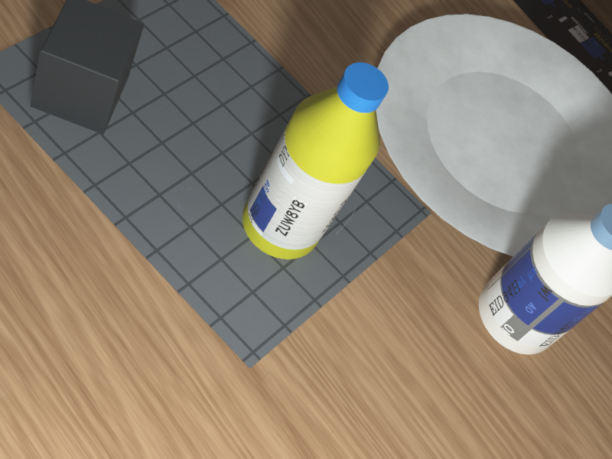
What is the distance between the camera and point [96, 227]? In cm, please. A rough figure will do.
Approx. 75 cm.

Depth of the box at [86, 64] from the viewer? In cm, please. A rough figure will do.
Approx. 73 cm.

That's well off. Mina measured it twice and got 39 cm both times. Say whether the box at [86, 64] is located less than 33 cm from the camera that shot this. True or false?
False.

